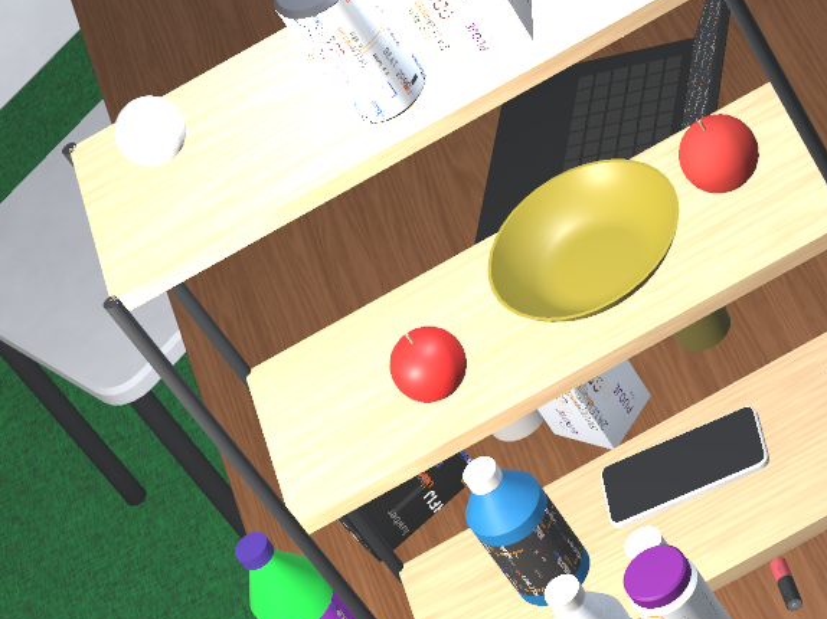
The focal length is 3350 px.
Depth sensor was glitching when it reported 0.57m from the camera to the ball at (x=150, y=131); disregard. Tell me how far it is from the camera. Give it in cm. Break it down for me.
True size ~ 5.1 cm
Opposite edges: (115, 131), (185, 131)
Apparent size = 185 - 115 = 70 px
Depth = focal length * true size / apparent size = 3350 * 5.1 / 70 = 244.1 cm
